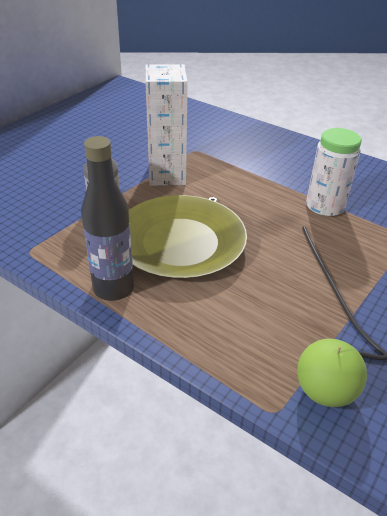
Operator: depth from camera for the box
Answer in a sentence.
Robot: Its depth is about 85.2 cm.
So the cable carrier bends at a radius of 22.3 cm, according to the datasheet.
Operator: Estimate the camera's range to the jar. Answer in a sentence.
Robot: The jar sits about 80.8 cm away.
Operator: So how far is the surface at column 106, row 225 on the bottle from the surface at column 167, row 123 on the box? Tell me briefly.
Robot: Estimated: 30.5 cm.
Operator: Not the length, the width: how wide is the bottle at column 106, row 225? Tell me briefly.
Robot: About 5.8 cm.
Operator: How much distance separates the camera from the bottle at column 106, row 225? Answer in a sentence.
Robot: The depth is 62.1 cm.
